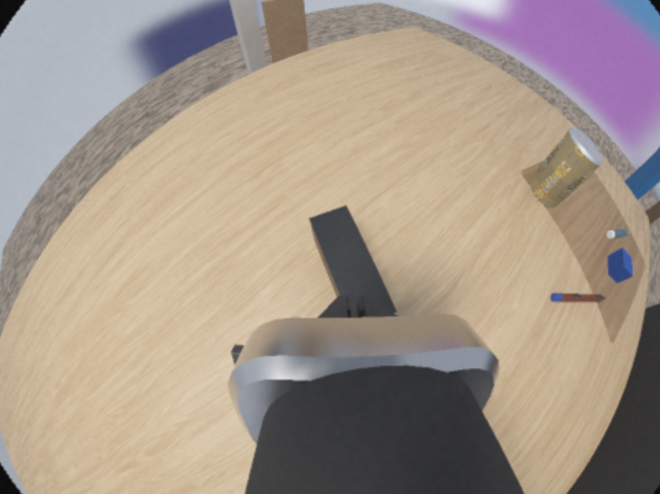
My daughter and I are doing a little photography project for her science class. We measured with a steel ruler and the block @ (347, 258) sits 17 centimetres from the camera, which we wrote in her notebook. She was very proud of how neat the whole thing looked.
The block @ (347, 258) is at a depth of 17 centimetres.
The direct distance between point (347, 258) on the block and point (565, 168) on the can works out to 26.1 centimetres.
